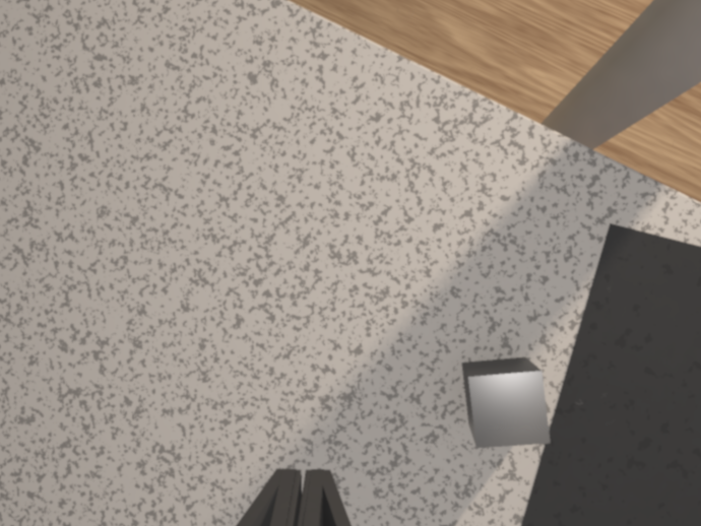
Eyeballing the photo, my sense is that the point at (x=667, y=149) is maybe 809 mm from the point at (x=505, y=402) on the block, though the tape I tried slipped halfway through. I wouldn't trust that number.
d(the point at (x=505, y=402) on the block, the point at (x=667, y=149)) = 815 mm.
